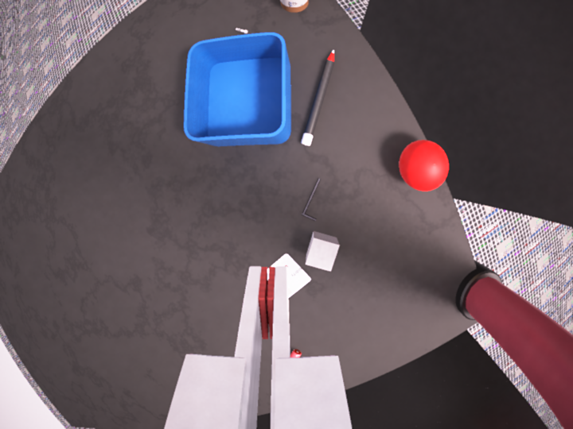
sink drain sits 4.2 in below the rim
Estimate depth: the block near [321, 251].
13.3 in
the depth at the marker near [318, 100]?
13.3 in
